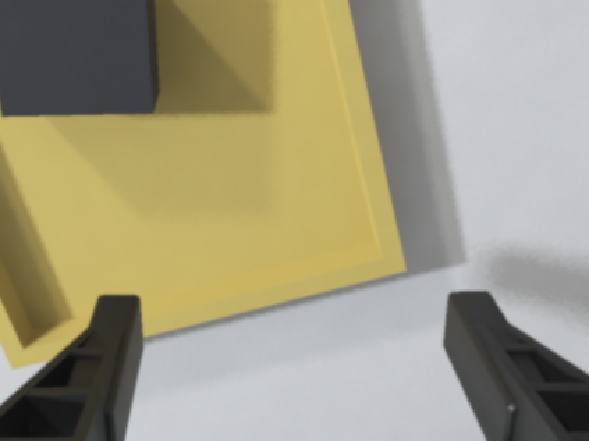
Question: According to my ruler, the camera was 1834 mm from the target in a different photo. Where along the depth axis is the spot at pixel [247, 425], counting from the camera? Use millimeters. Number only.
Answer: 227

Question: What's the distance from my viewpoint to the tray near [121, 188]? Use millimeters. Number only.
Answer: 189

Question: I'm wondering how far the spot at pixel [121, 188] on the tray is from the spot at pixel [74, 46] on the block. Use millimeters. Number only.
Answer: 45

